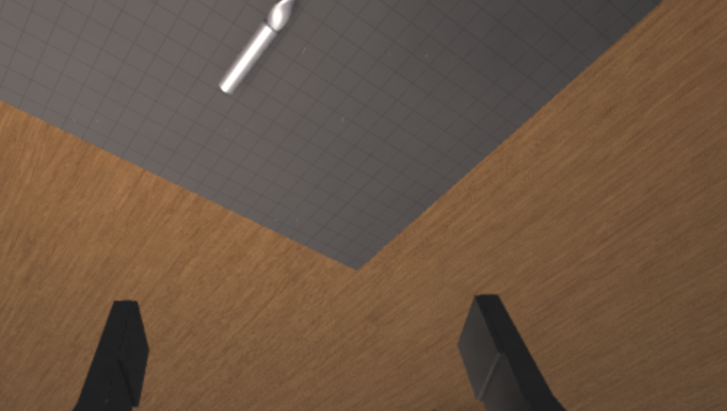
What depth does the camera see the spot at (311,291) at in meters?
1.79 metres
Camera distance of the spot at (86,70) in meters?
0.311 metres
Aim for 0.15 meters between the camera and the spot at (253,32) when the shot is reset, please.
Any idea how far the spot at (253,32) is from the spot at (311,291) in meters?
1.53 metres
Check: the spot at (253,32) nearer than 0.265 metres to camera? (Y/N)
N
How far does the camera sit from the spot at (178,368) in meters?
1.984 metres
